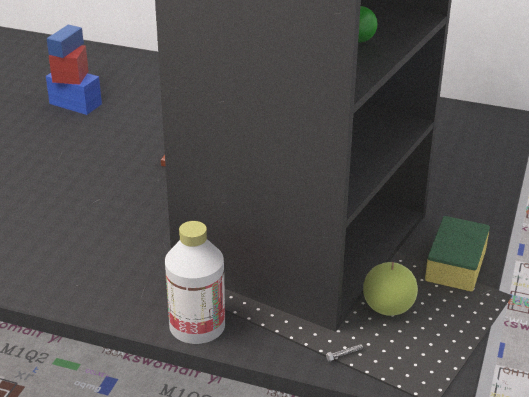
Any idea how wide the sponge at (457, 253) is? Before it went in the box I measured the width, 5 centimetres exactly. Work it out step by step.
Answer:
Real size ≈ 5.0 cm (given)
Answer: 5.0 cm
